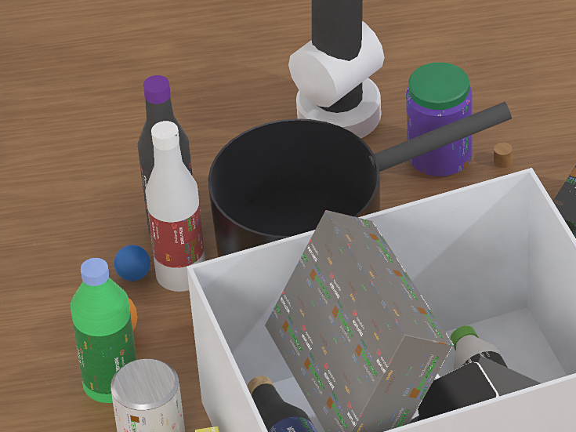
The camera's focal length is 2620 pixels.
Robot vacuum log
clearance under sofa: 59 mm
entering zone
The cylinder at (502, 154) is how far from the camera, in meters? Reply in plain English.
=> 3.19 meters or so.
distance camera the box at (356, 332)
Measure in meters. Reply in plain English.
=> It's roughly 2.69 meters from the lens.
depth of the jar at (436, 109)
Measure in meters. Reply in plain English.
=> 3.12 meters or so.
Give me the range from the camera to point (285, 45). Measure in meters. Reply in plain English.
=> The camera is 3.39 meters from point (285, 45).
